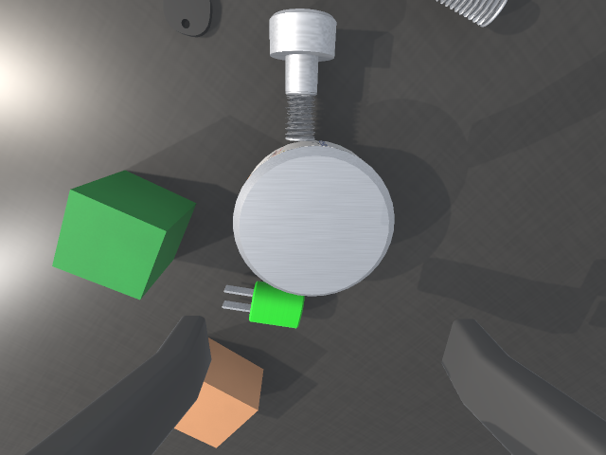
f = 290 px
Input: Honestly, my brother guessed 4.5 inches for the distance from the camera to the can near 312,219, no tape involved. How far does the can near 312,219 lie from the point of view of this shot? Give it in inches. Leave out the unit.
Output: 5.8
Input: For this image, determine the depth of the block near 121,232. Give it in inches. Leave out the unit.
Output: 5.4
